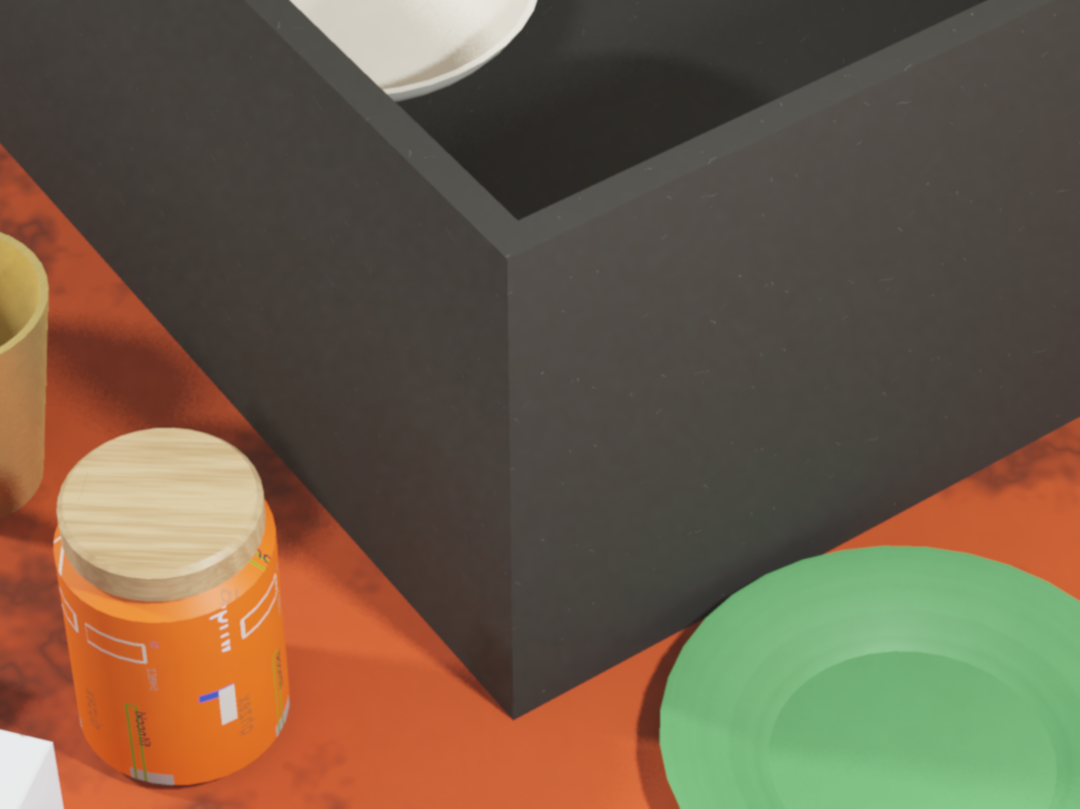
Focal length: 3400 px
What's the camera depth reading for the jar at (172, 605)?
110.6 cm

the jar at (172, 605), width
7.2 cm

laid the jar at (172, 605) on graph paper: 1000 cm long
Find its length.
I think there's been a mix-up: it looks like 12.4 cm, not 1000 cm.

